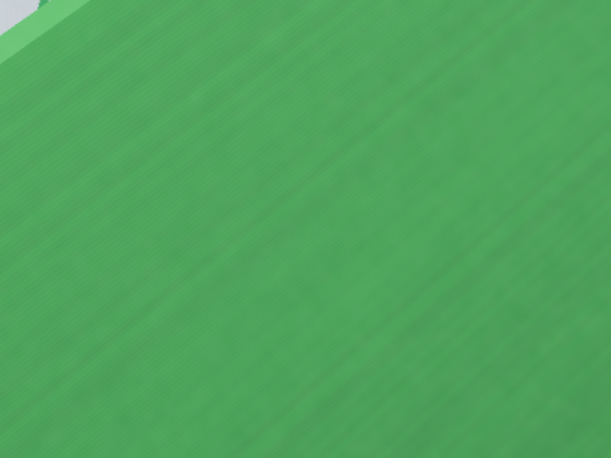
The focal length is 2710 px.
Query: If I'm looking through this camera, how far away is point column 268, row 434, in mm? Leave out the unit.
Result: 308
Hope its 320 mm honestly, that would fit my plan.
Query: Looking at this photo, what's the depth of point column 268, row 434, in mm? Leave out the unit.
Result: 308
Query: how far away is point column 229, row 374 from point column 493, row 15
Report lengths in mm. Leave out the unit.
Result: 55
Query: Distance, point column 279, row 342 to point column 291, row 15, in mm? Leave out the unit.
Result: 38
